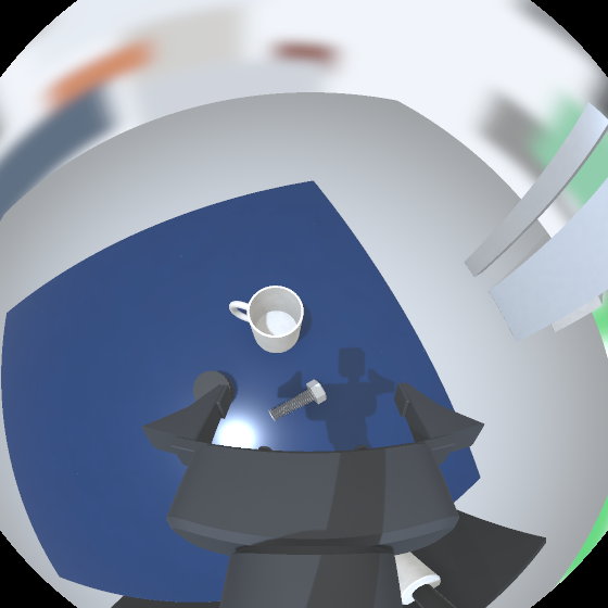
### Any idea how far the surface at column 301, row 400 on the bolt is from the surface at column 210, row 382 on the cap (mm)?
135mm

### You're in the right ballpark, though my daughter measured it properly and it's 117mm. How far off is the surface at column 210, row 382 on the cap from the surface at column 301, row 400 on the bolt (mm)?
117mm

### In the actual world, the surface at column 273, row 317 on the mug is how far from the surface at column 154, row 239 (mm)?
294mm

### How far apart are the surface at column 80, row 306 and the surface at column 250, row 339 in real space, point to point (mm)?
360mm

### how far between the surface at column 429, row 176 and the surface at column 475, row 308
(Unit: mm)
1405mm

